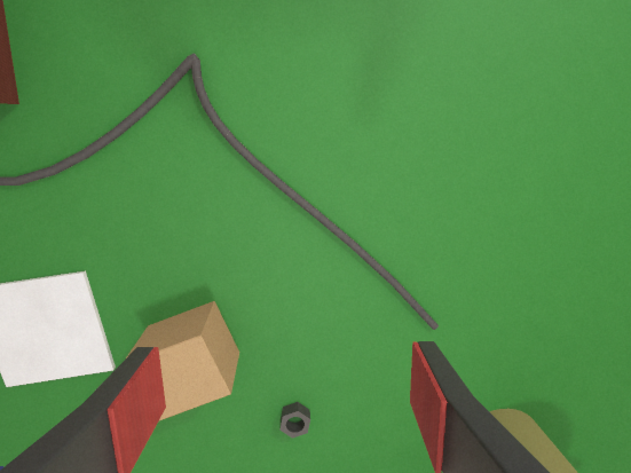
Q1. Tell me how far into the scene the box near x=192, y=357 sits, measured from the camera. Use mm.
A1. 295

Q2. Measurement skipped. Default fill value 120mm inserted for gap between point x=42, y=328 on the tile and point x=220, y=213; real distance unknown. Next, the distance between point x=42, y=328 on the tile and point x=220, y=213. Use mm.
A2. 175

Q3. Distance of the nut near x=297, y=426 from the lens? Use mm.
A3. 380

